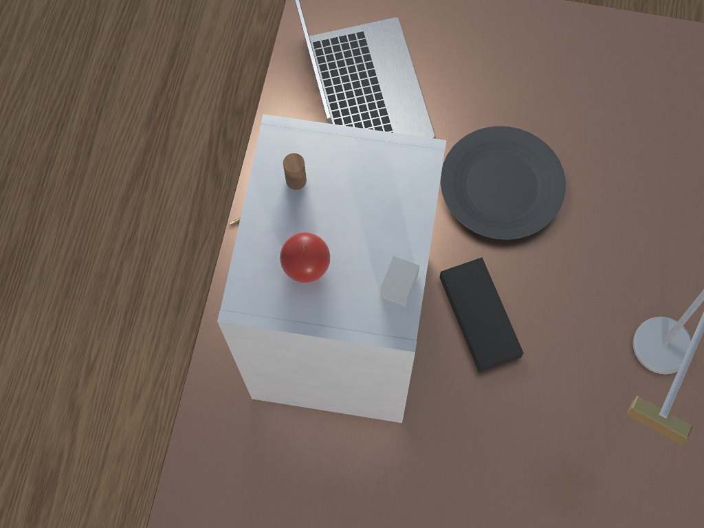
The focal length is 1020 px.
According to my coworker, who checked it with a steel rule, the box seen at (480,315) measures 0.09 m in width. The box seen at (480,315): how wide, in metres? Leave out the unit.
0.09

